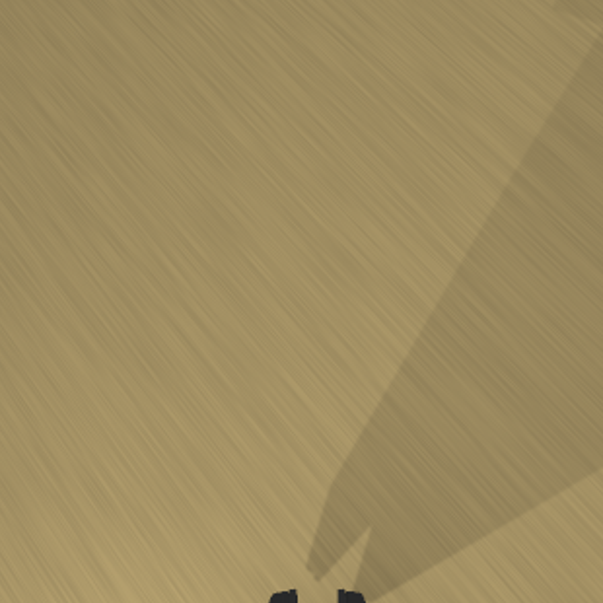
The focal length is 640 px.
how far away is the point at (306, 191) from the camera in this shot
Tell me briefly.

12.4 centimeters.

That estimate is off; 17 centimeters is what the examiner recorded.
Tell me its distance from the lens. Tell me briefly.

The depth is 17 centimeters.

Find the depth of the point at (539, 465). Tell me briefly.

Depth: 14.9 centimeters.

